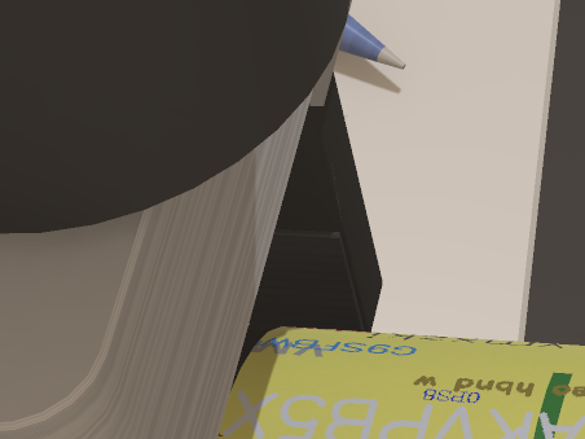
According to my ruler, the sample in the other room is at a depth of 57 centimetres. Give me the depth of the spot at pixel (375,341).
about 36.4 centimetres

